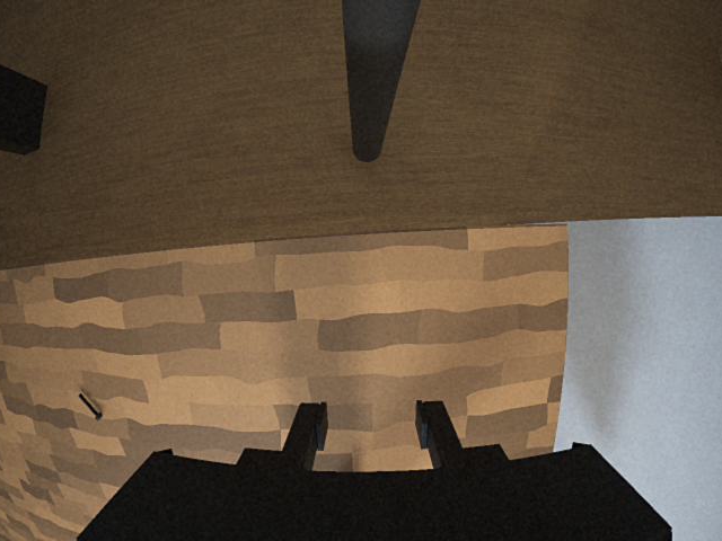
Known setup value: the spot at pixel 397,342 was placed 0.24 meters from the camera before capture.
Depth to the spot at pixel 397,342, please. 0.24 meters
